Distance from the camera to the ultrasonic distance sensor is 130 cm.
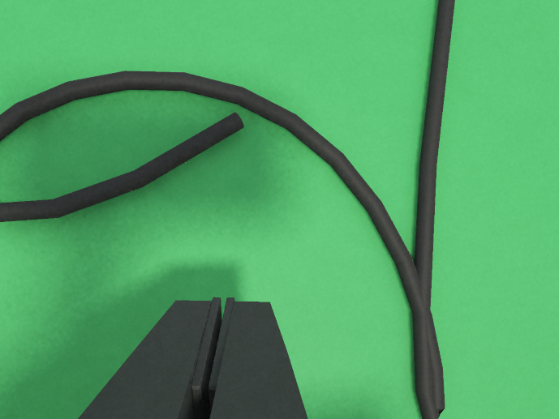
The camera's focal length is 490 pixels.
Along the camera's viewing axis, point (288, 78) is 12 cm out.
